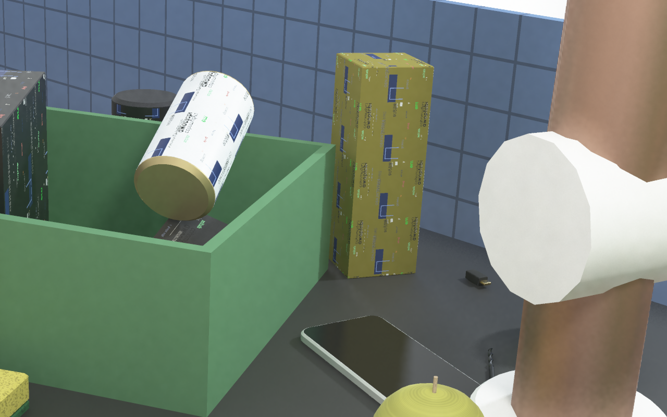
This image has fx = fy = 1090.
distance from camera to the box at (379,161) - 968 millimetres
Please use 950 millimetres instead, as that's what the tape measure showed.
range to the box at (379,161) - 950 millimetres
